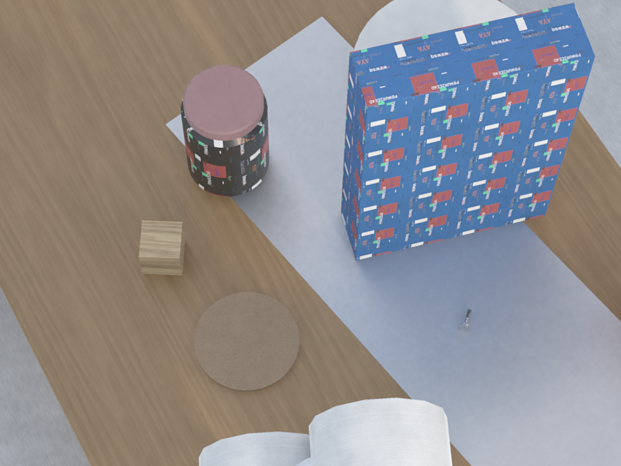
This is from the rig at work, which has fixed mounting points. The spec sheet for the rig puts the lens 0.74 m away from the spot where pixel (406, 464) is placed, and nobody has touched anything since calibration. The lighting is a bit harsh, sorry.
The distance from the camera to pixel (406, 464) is 0.74 m.
